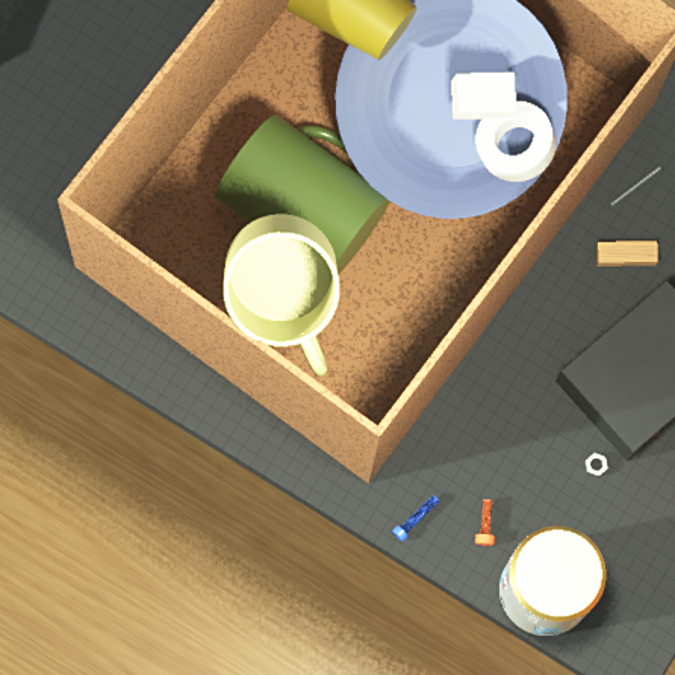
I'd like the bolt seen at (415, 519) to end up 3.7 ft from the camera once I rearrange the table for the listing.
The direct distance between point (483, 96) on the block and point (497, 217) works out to 0.6 ft.
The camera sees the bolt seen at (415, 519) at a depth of 7.8 ft.
